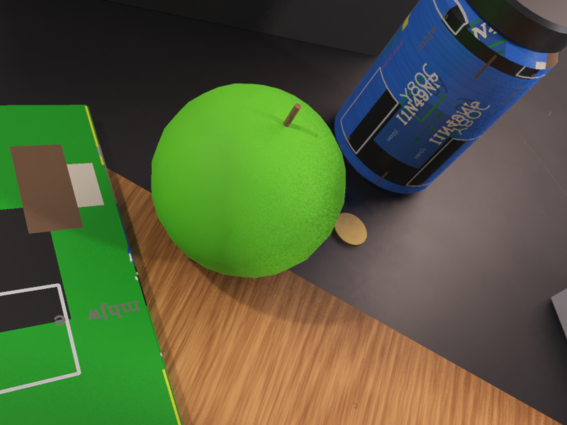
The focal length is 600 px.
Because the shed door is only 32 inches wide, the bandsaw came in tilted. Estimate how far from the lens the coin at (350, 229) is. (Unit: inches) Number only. 12.1
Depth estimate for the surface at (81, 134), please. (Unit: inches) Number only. 10.2
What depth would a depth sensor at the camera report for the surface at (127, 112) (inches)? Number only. 11.4
